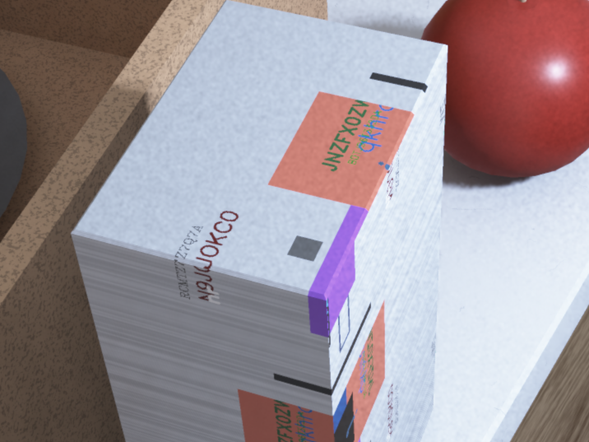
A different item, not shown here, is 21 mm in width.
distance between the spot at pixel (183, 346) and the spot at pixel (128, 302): 17 mm.
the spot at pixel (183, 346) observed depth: 317 mm.
